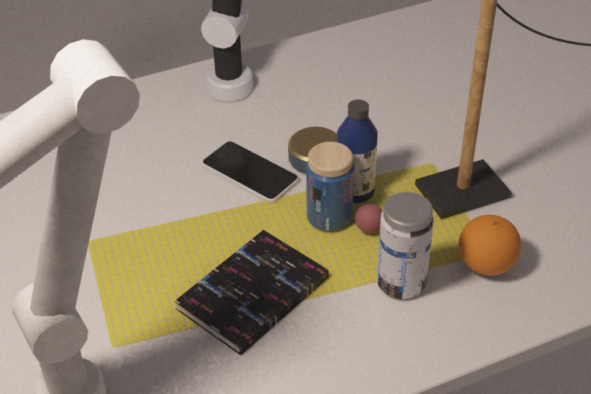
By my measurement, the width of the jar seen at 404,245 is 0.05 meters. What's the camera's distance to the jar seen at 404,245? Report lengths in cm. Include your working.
True size = 5.0 cm (from the question)
Edge pixels: (379, 243), (430, 247)
Size in pixels = sqrt((430 - 379)**2 + (247 - 243)**2) = 51 px
Focal length ~ 970 px
Depth = focal length * true size / size in pixels = 970 * 5.0 / 51 = 95.1 cm
